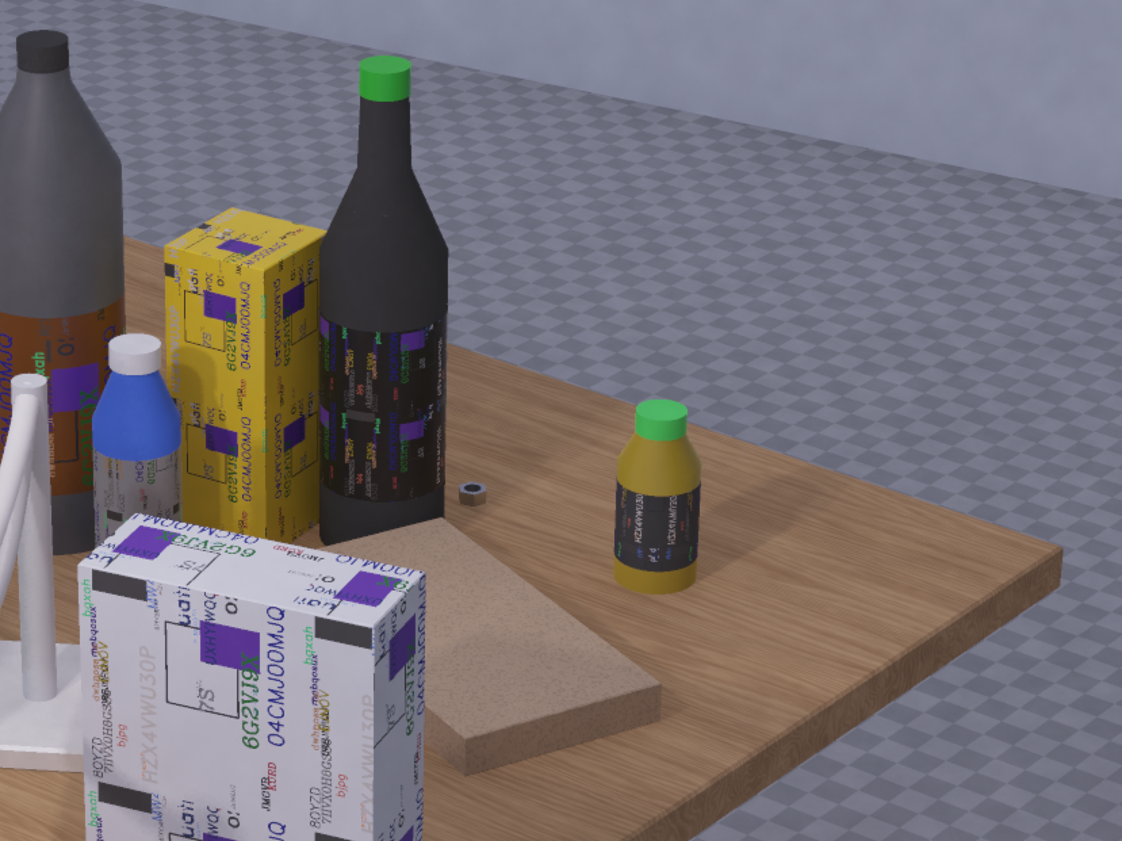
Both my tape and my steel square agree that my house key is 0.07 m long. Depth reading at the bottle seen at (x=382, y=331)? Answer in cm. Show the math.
Actual size ≈ 28.8 cm
Endpoints: (383, 56), (383, 531)
Size in the image = 531 - 56 = 475 px
Focal length ≈ 4060 px
Distance from the camera = focal length · actual size / size in the image = 4060 · 28.8 / 475 = 246.2 cm
